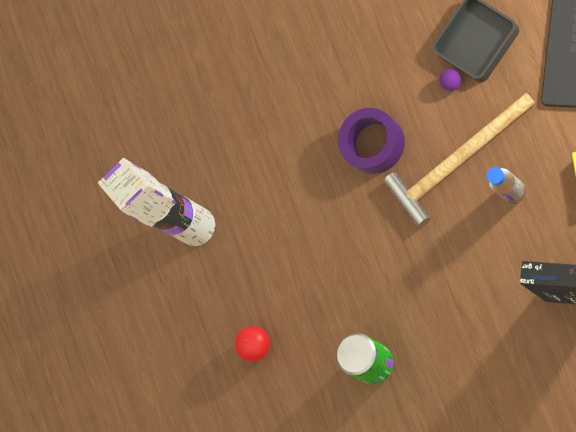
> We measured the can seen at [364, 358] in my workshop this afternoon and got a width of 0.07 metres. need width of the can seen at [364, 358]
0.07 metres
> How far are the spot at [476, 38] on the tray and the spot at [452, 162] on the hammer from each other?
0.23 metres
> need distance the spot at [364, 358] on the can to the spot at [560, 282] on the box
0.38 metres
